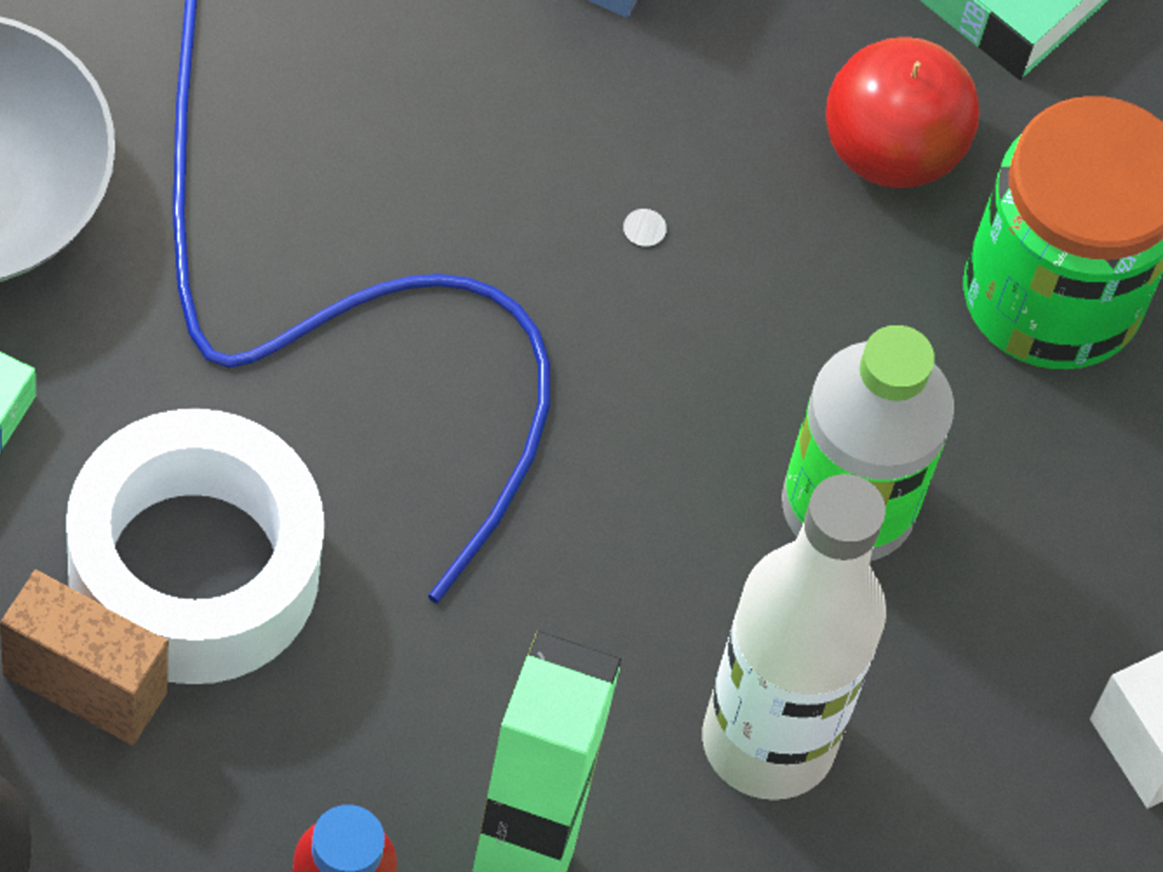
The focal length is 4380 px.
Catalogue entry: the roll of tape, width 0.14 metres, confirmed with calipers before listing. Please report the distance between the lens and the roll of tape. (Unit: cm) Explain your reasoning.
Actual size ≈ 14.0 cm (from the question)
Edge pixels: (104, 444), (298, 631)
Size in the image = √((298 − 104)² + (631 − 444)²) = 269 px
Distance = focal length × actual size ÷ size in the image = 4380 × 14.0 ÷ 269 = 228.0 cm
